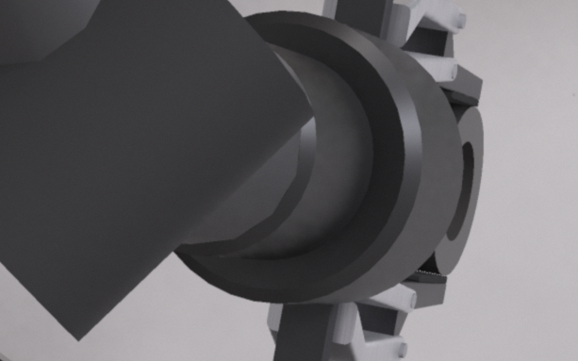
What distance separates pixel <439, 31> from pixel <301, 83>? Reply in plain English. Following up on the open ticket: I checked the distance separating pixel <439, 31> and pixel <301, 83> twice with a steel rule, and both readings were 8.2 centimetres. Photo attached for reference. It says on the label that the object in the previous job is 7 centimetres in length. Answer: Between pixel <439, 31> and pixel <301, 83>, the distance is 8.2 centimetres.
